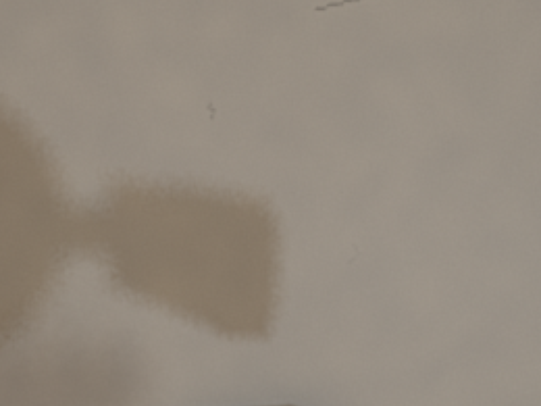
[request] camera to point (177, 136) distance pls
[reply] ~221 mm
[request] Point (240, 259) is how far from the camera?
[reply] ~224 mm
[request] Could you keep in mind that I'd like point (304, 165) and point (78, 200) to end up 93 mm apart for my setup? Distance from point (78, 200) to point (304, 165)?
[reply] ~61 mm
